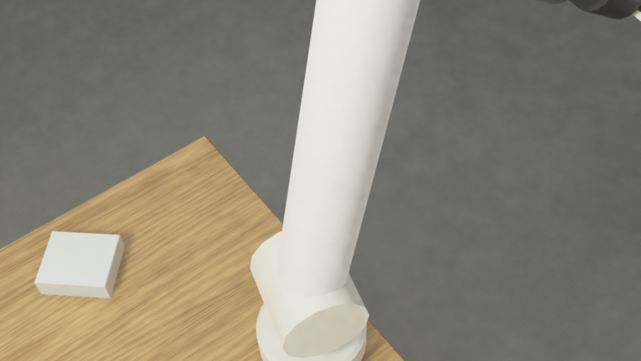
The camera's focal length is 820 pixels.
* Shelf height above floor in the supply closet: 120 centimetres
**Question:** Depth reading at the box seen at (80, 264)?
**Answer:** 82 centimetres

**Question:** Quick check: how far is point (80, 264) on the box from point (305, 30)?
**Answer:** 135 centimetres

